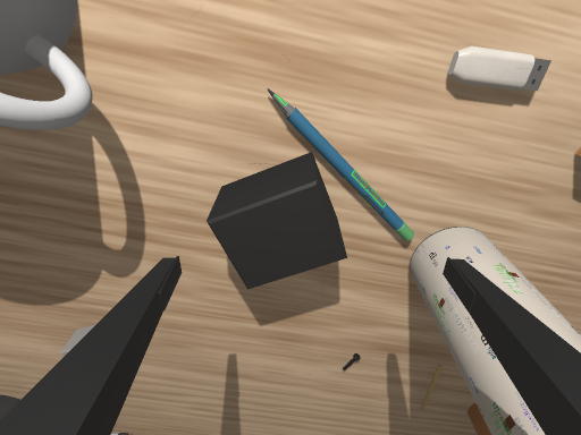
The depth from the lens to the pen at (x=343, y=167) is 18.5 cm.
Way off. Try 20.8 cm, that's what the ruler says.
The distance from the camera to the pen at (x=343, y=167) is 20.8 cm.
